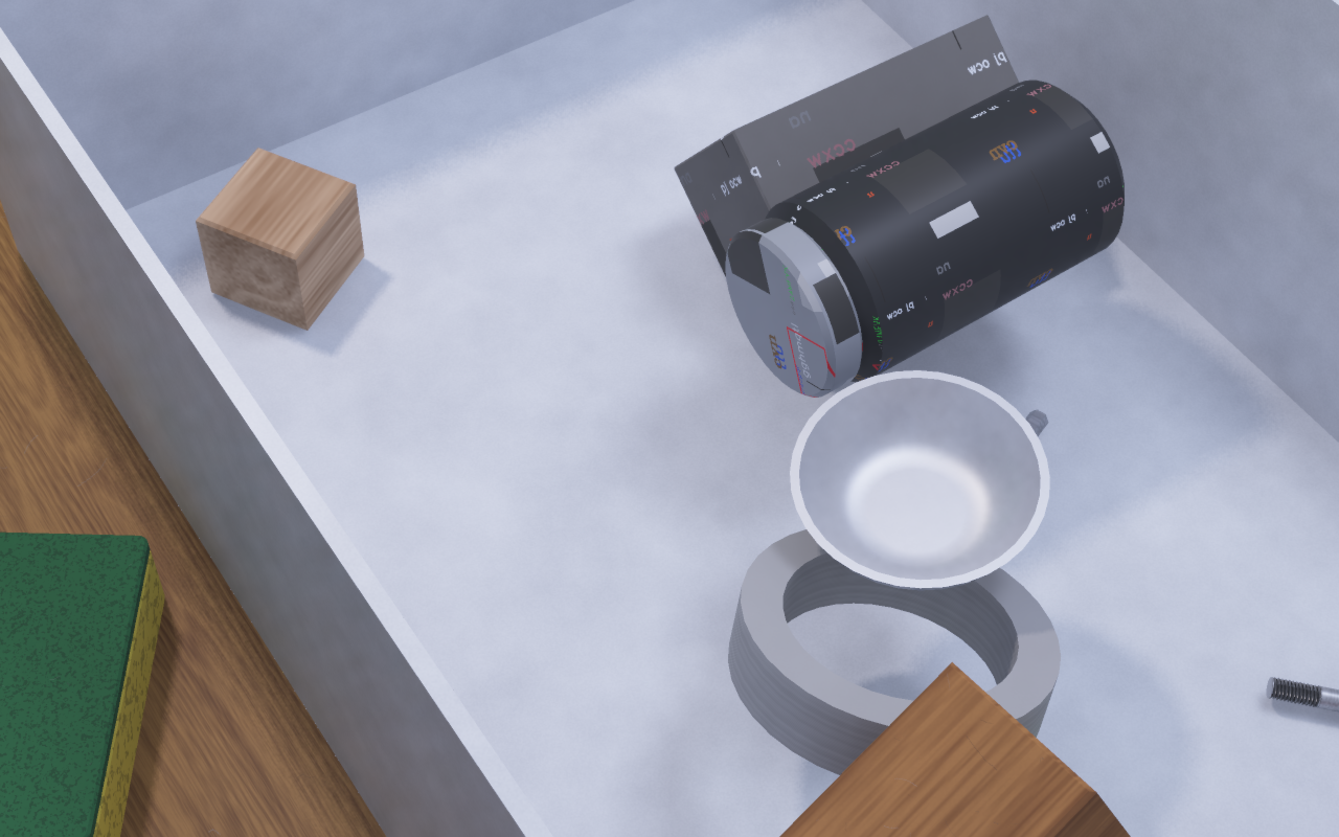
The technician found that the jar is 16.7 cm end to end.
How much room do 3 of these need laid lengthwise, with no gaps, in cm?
50.1 cm
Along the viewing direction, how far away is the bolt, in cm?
74.6 cm
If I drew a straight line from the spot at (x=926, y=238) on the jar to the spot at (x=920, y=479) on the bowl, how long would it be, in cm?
9.4 cm
